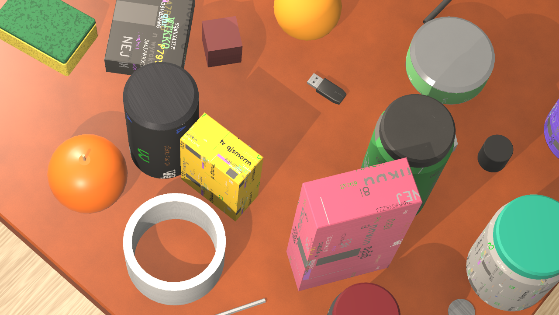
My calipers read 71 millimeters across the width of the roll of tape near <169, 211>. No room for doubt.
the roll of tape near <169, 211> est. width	71 millimeters.
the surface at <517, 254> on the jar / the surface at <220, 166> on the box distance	210 millimeters.
